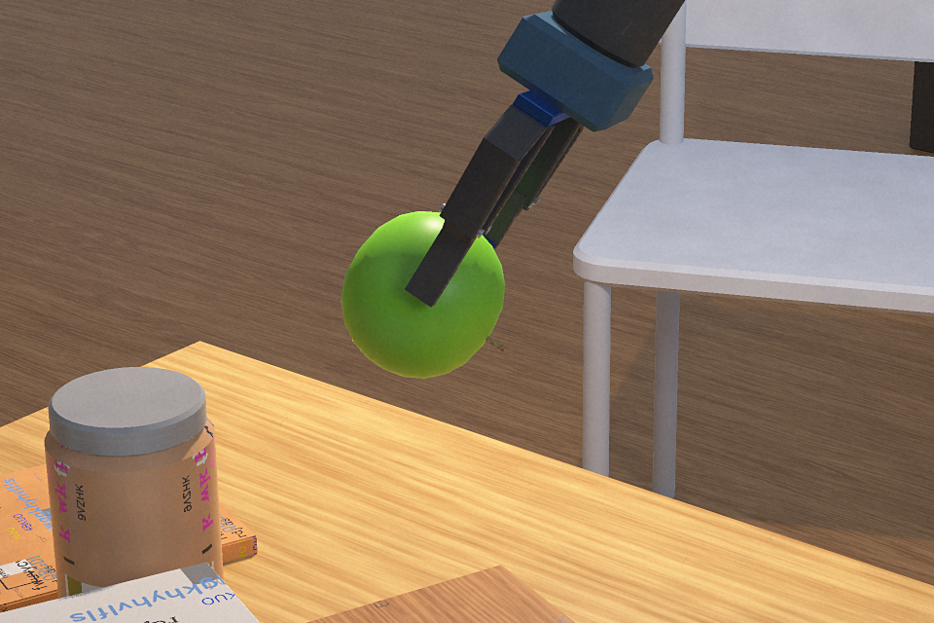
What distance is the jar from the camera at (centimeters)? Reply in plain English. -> I'd say 102.9 centimetres.
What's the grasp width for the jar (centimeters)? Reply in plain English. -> Around 7.8 centimetres across.
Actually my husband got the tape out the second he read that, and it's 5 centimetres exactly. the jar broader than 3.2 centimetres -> yes
